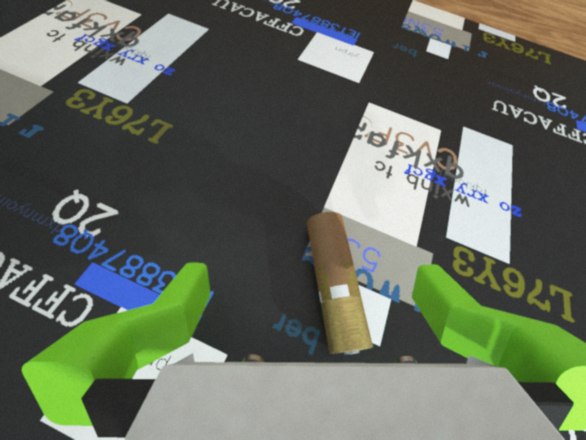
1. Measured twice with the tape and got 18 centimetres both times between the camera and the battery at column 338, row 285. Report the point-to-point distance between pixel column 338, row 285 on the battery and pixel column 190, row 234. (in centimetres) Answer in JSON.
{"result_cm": 12.2}
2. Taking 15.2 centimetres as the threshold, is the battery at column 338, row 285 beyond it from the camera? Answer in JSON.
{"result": true}
